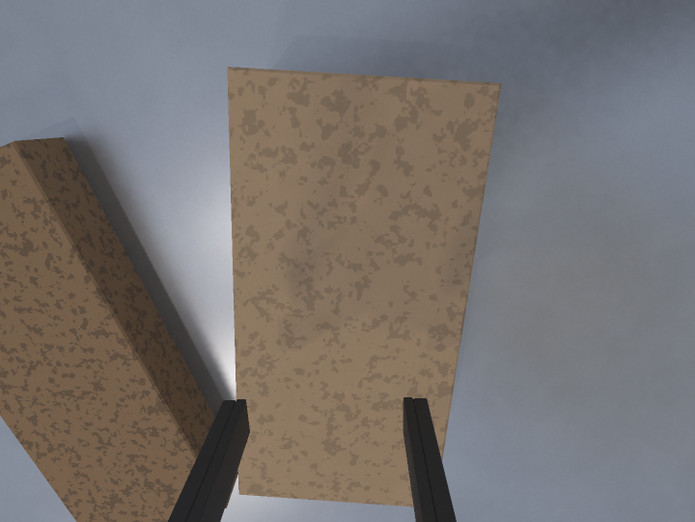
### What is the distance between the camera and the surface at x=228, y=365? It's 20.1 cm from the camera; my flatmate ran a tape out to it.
20.1 cm

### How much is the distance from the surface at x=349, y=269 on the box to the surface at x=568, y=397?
13.5 cm

